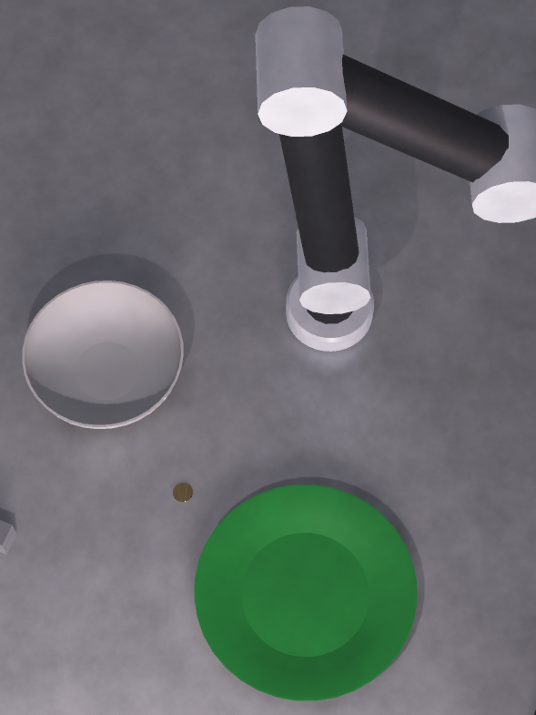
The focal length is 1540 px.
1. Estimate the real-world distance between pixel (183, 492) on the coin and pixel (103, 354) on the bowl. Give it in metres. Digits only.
0.21
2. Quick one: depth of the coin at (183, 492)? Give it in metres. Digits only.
1.87
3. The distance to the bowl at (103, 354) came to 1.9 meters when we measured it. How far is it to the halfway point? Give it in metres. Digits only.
0.95
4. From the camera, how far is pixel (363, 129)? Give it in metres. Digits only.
1.48
